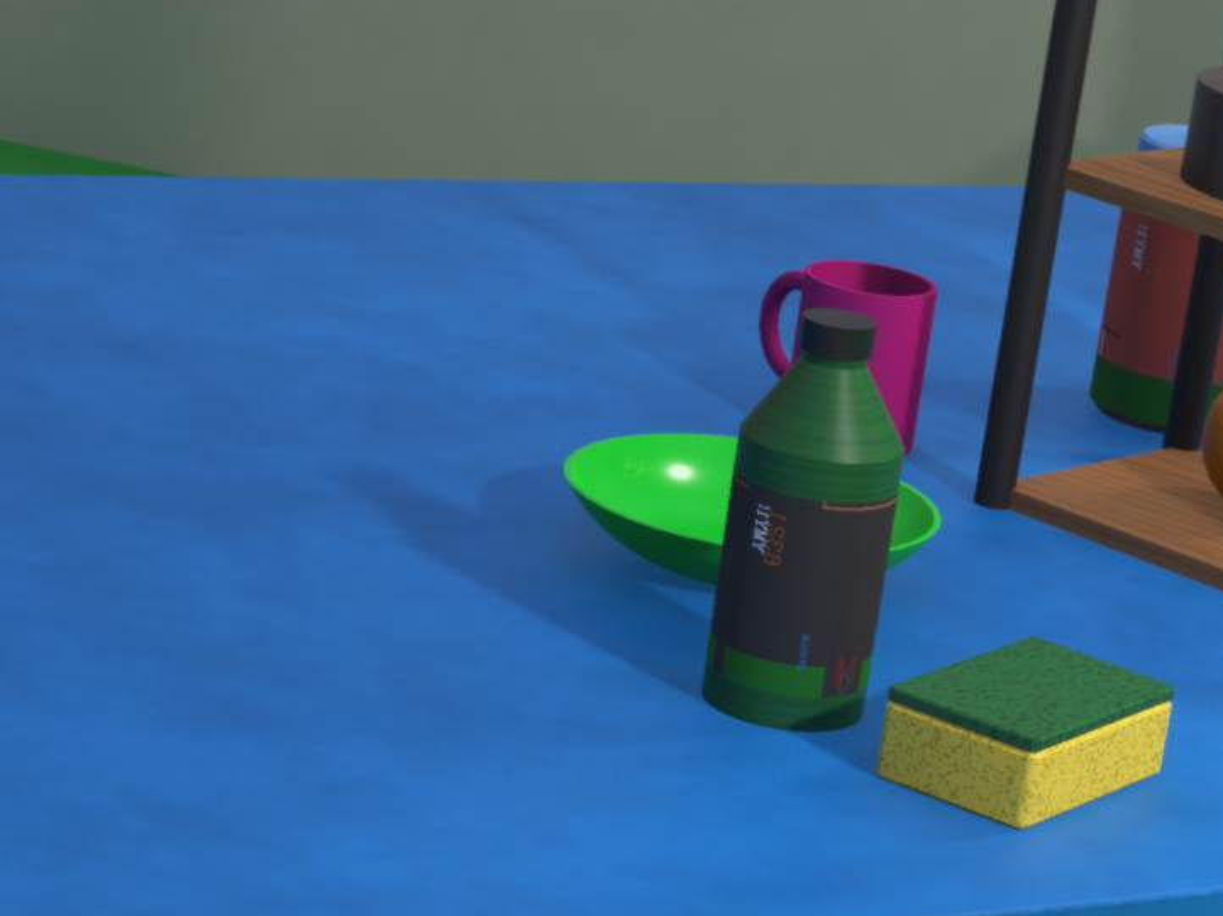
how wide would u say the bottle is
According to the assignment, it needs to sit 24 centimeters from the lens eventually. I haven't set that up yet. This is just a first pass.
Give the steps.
Distance from the camera ≈ 171.1 cm
Opposite edges: (729, 507), (891, 531)
Size in pixels = √((891 - 729)² + (531 - 507)²) = 164 px
Focal length ≈ 4300 px
Real size = distance from the camera × size in pixels / focal length = 171.1 × 164 / 4300 = 6.5 cm
